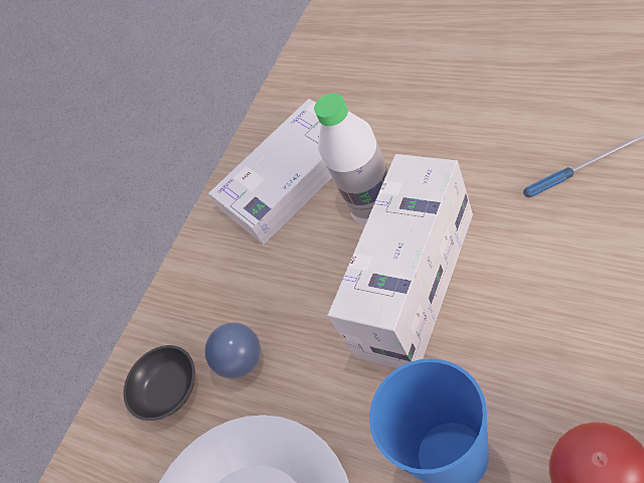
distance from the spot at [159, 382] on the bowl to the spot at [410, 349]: 28.3 centimeters.
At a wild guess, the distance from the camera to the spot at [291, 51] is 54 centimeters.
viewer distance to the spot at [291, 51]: 100.4 centimeters.
